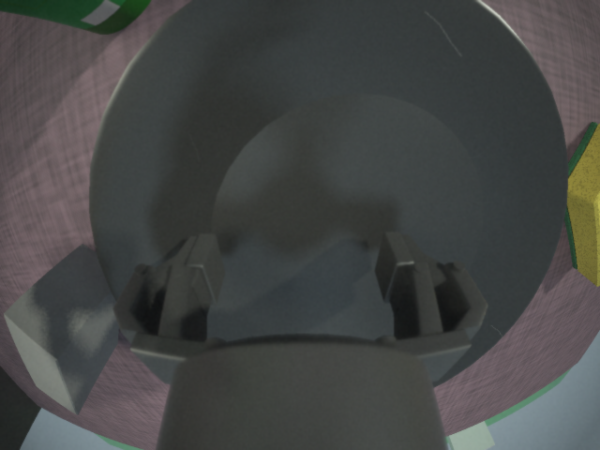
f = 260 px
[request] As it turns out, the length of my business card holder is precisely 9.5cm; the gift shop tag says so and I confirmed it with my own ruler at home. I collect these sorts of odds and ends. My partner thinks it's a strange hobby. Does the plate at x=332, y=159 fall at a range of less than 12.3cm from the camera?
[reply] Yes.
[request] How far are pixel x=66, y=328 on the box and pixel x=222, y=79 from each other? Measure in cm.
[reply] Approx. 11.6cm.
